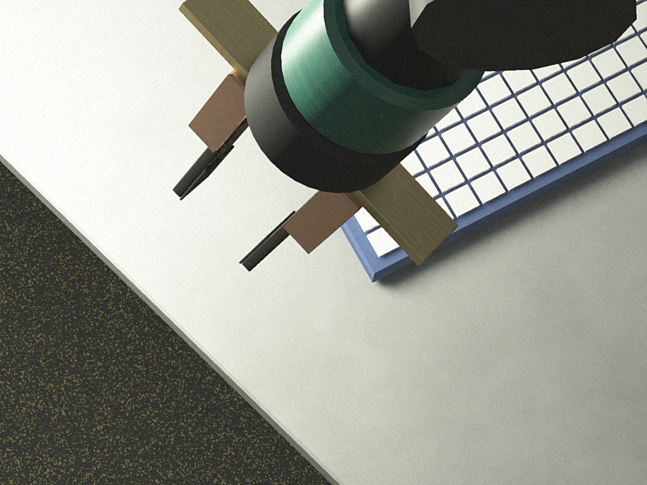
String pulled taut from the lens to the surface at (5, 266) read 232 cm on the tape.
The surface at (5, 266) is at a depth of 232 cm.
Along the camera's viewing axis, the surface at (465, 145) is 120 cm out.
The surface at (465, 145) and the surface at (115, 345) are 118 cm apart.
